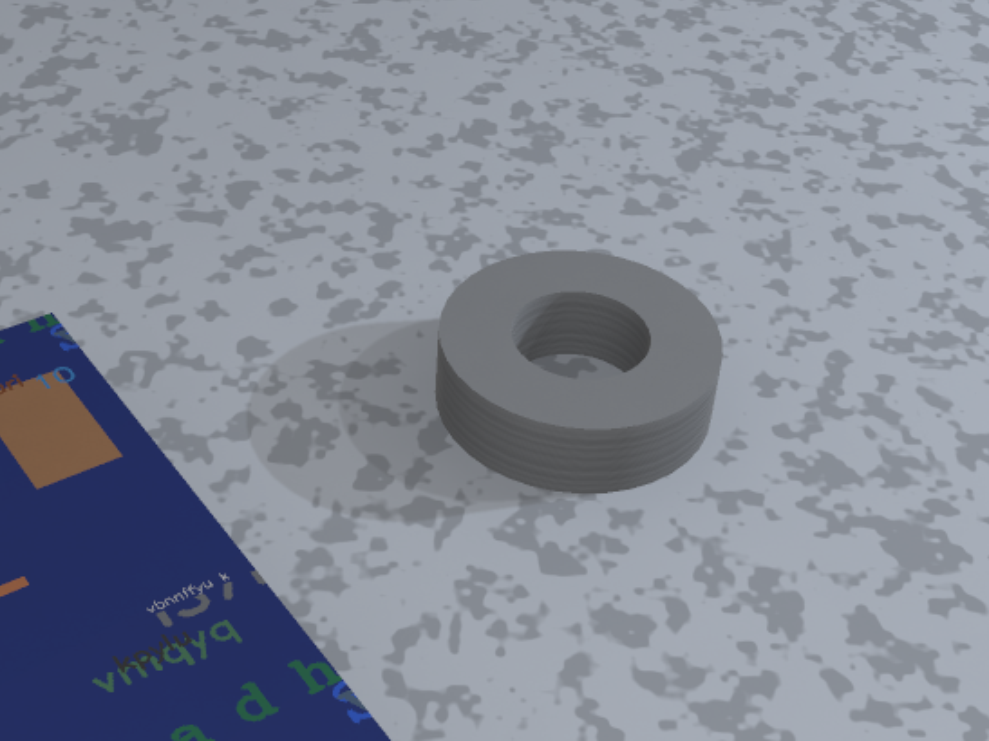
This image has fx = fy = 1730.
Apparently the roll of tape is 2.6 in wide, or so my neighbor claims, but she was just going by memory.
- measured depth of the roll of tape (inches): 14.6
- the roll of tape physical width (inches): 2.5
